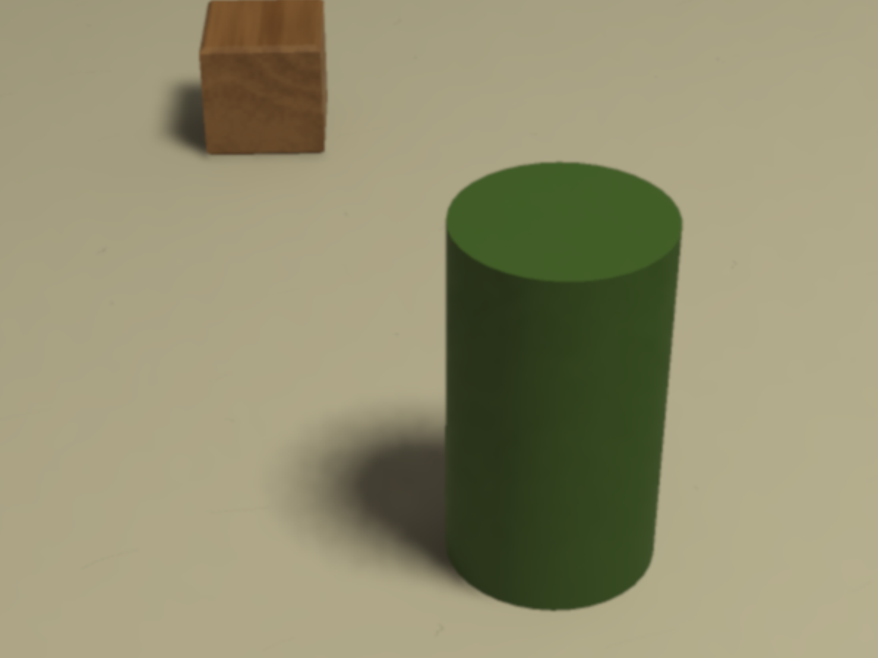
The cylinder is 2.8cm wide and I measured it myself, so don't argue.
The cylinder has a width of 2.8cm.
